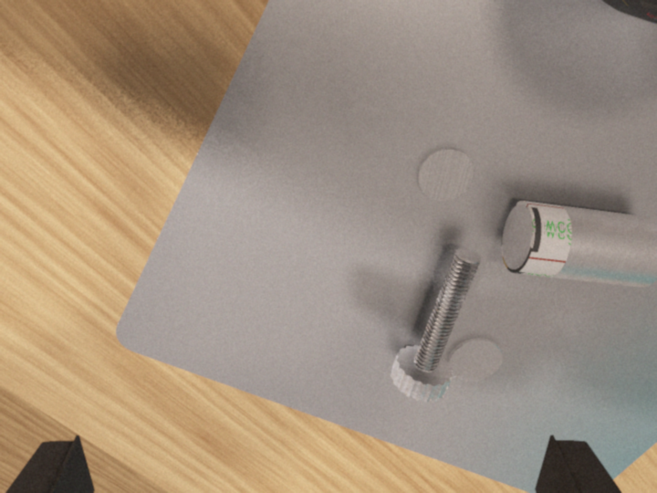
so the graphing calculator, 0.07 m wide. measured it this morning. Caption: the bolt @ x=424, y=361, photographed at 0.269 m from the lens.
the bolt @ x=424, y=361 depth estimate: 0.269 m
